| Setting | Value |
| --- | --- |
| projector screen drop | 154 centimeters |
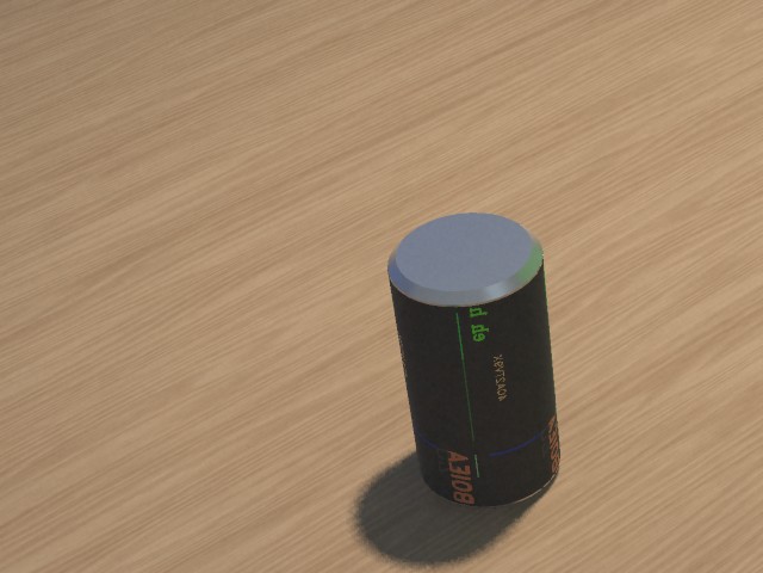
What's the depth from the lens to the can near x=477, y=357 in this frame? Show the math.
True span ~ 13.2 cm
Edge pixels: (457, 214), (503, 505)
Apparent span = sqrt((503 - 457)**2 + (505 - 214)**2) = 295 px
Focal length ~ 1510 px
Distance from the camera = focal length * true span / apparent span = 1510 * 13.2 / 295 = 67.6 cm
